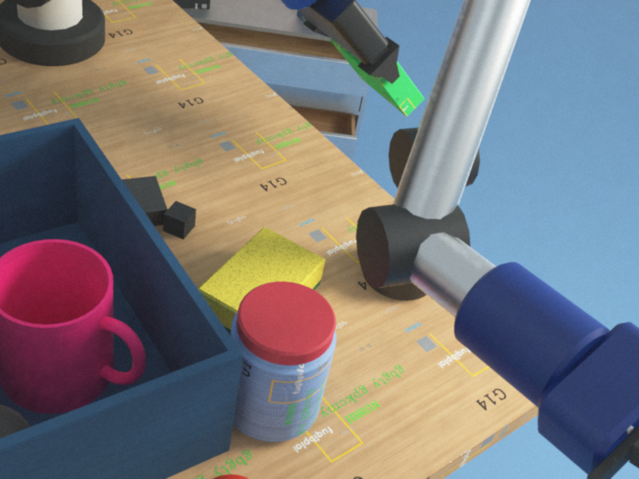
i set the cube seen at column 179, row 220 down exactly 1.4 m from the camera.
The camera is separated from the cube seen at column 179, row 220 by 1.4 m.
